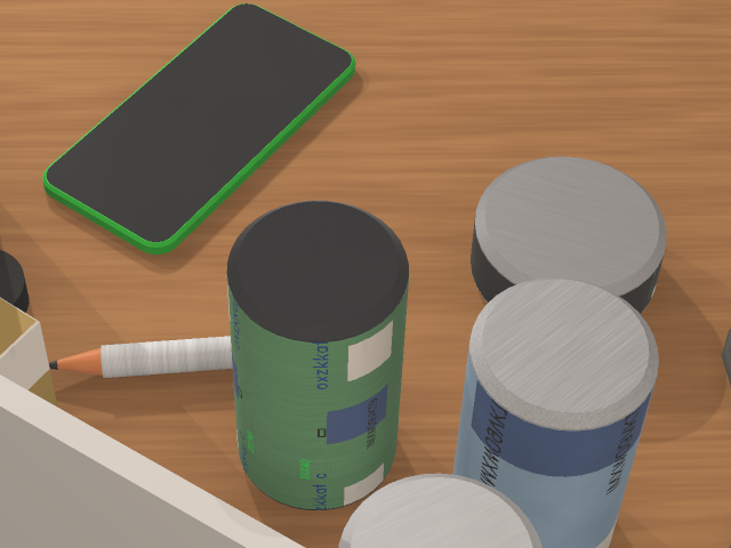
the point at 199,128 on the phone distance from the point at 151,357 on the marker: 14.1 centimetres.
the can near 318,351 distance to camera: 57.3 centimetres.
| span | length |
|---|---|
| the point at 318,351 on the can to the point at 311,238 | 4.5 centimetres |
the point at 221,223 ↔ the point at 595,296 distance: 23.5 centimetres.
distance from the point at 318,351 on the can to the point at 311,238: 4.5 centimetres.
